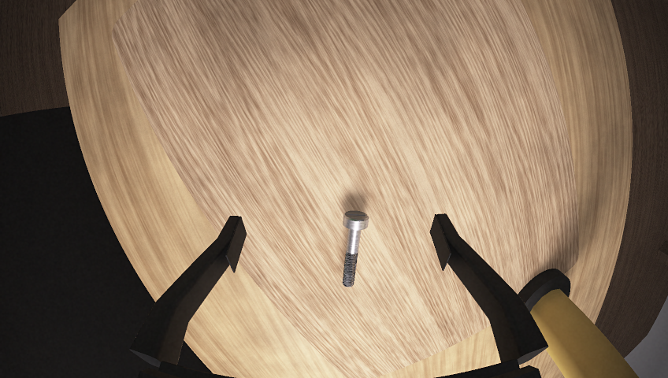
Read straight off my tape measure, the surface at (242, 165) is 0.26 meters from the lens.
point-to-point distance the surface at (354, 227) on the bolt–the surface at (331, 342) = 0.2 meters
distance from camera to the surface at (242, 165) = 0.26 meters
